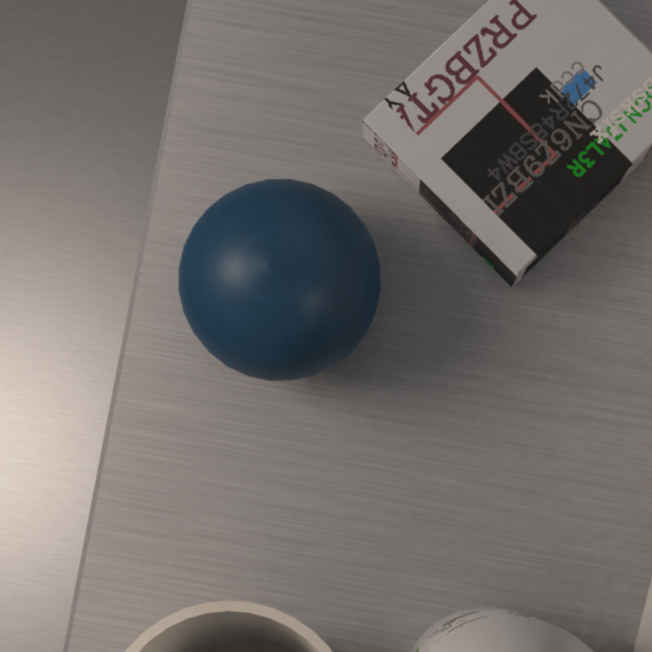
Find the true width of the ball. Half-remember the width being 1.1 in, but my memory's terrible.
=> ~2.6 in
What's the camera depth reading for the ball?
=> ~24 in
